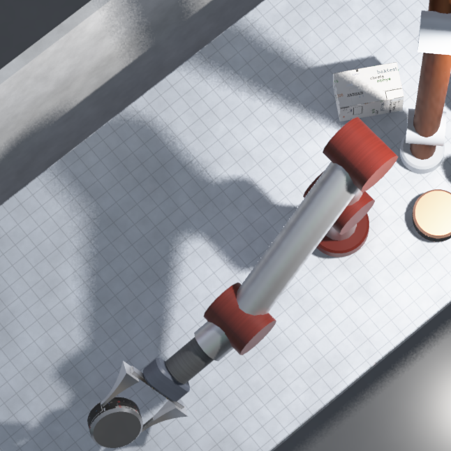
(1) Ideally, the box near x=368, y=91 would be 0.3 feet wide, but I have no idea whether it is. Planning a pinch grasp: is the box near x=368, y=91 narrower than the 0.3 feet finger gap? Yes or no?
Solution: no
